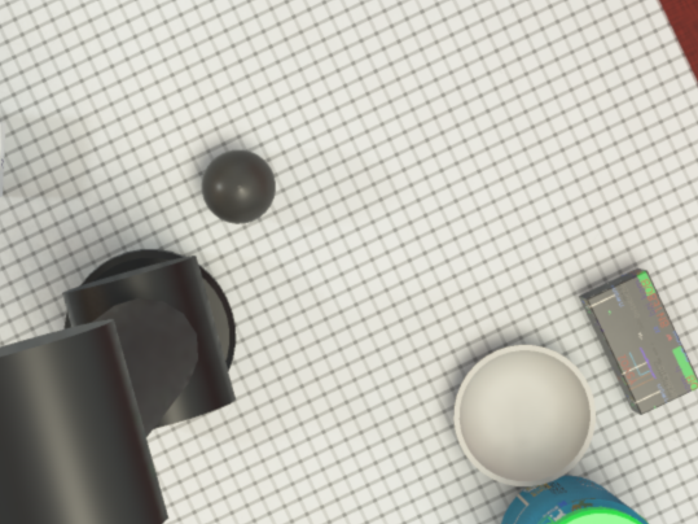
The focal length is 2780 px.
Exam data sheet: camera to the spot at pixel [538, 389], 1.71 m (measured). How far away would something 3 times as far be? 5.13 m
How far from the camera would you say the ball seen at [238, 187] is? about 1.65 m
